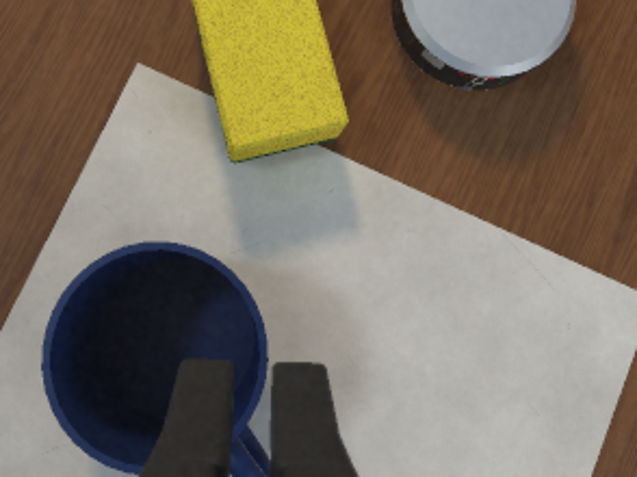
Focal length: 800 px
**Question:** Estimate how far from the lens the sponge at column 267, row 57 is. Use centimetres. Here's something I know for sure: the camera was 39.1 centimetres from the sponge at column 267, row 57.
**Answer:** 39.1

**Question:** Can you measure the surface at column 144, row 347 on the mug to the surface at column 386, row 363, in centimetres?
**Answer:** 12.6

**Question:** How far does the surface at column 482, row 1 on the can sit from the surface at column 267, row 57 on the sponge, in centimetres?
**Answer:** 11.7

